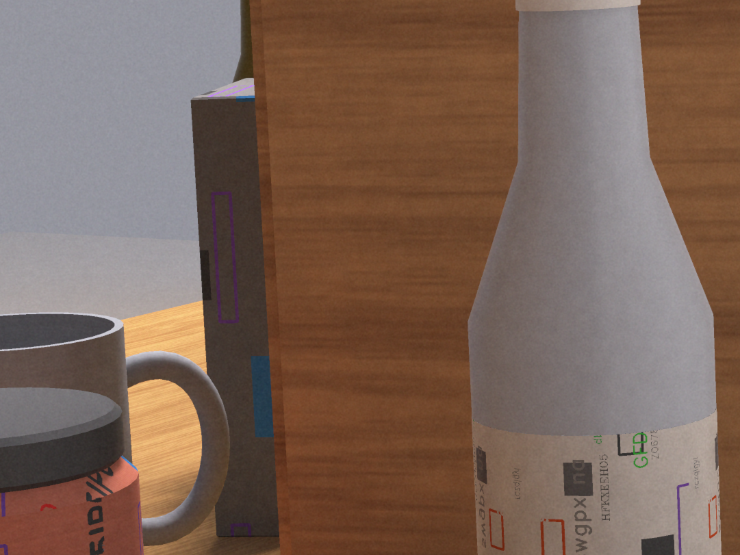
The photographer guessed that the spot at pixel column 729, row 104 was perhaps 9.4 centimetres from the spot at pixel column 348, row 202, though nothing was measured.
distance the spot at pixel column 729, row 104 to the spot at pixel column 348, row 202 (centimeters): 12
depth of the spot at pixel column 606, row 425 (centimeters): 63
